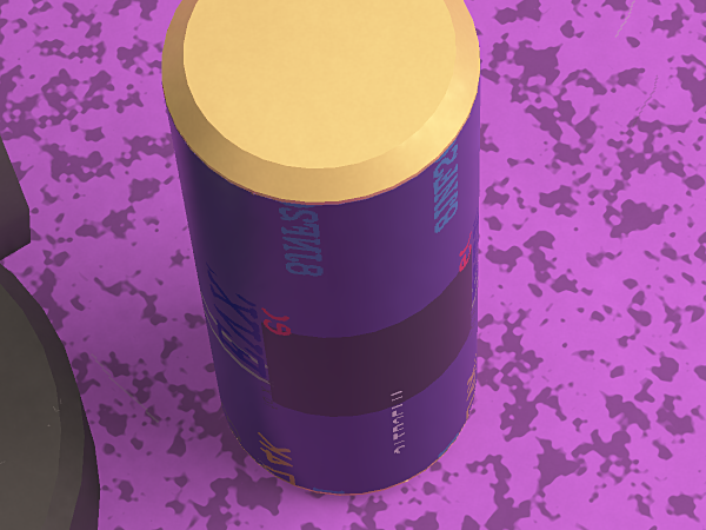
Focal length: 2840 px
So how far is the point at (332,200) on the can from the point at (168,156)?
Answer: 15.8 centimetres.
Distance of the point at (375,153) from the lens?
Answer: 45.9 centimetres.
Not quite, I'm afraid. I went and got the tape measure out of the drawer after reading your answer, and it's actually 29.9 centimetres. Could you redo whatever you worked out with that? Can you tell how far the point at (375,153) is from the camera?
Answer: 29.9 centimetres.
